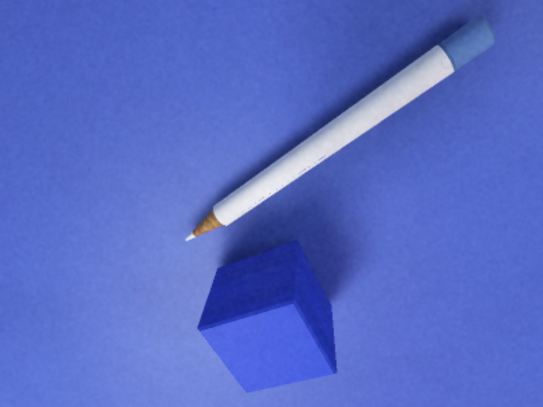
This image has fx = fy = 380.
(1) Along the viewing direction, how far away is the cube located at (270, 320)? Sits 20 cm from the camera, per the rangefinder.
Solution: 20 cm.
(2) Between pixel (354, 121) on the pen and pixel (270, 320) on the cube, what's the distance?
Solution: 11.3 cm.
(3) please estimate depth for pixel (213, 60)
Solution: 20.2 cm.
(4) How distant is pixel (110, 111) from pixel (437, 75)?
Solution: 17.4 cm.
